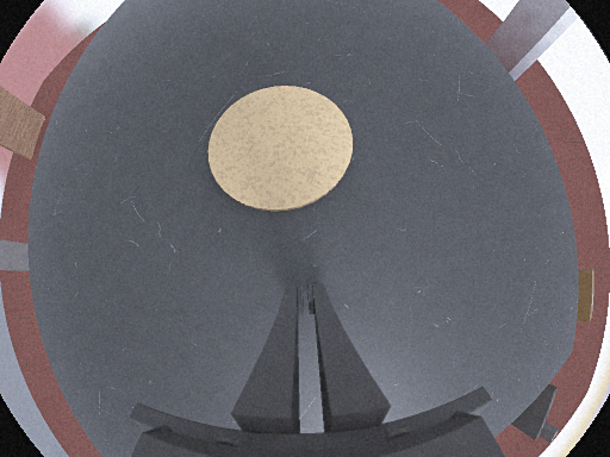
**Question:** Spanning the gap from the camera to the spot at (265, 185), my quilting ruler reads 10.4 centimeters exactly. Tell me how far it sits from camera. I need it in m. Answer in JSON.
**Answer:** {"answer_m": 0.104}

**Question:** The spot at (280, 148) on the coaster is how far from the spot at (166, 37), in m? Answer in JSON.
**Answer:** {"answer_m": 0.216}

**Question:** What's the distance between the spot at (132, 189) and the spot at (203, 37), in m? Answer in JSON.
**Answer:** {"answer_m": 0.155}

